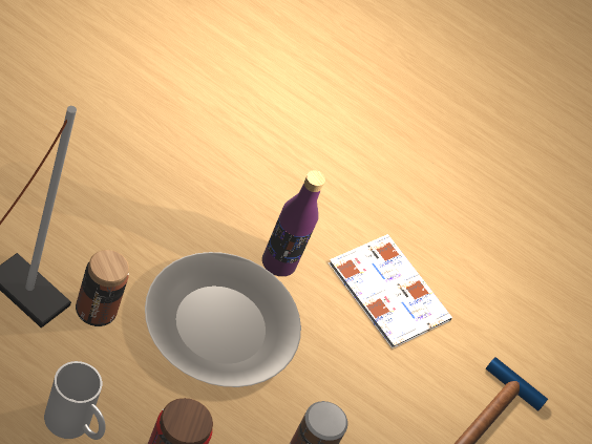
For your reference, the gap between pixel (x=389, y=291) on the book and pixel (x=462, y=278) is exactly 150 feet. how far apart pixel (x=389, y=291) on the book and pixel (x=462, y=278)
That 150 feet doesn't fit this picture. I'd estimate 0.5 feet.
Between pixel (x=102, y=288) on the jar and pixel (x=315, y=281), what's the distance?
1.3 feet or so.
